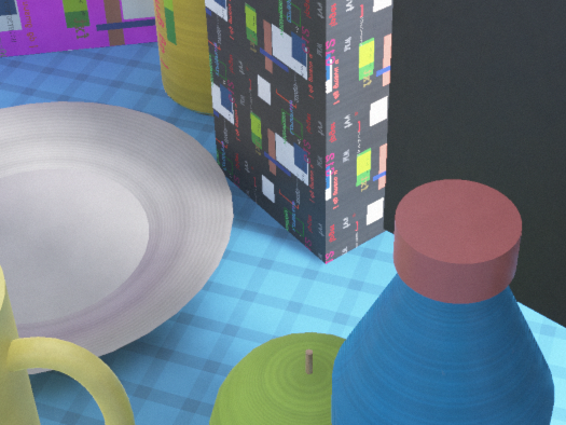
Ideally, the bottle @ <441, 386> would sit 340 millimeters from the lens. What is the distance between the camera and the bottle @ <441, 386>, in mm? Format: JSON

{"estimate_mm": 282}

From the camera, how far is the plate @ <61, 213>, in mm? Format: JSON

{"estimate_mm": 563}

